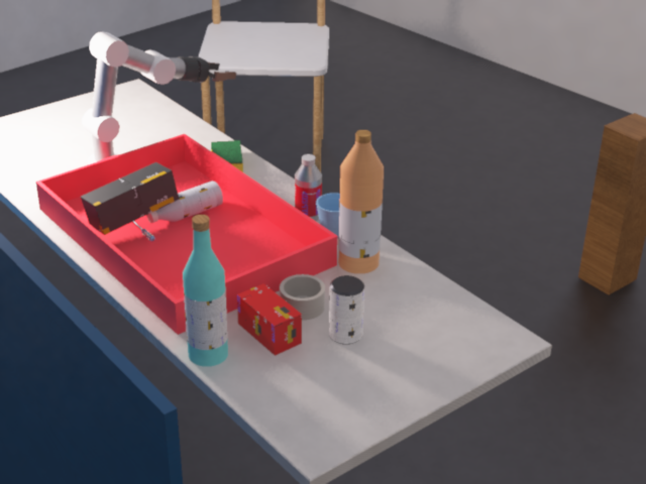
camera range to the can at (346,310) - 2 m
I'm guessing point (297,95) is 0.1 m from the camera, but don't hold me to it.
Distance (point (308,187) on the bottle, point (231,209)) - 0.2 m
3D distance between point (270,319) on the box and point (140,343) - 1.1 m
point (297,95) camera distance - 4.5 m
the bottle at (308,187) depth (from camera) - 2.4 m
